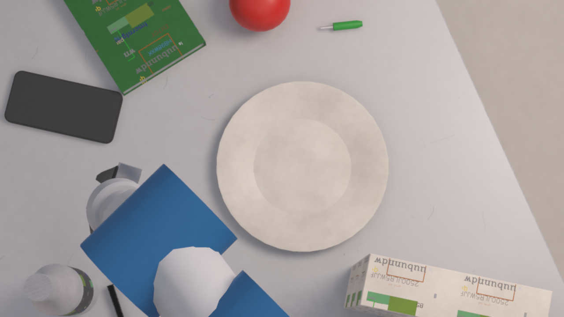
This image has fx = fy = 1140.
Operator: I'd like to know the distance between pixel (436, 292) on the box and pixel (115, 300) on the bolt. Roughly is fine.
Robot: About 46 centimeters
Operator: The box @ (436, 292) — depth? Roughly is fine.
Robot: About 118 centimeters
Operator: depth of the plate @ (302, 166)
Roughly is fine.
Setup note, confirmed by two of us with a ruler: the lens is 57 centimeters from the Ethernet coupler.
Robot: About 149 centimeters
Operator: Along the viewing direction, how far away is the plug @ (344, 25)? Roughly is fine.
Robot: About 151 centimeters
